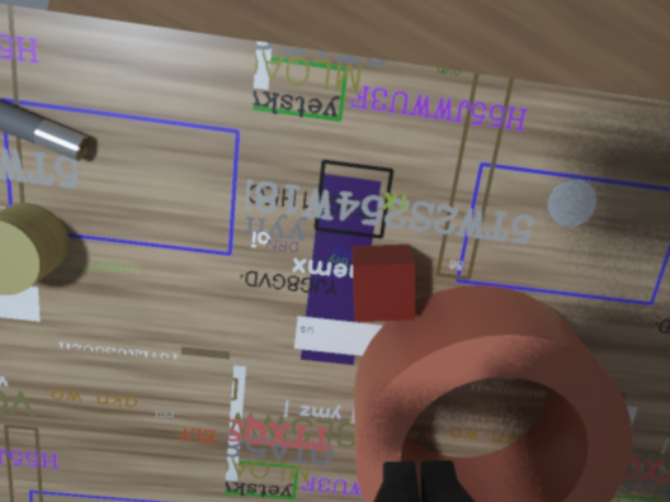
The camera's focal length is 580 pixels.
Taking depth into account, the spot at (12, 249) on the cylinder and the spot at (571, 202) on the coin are 0.224m apart.
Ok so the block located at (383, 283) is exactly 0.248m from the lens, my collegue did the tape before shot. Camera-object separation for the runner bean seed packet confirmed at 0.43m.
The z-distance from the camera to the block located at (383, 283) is 0.248m.
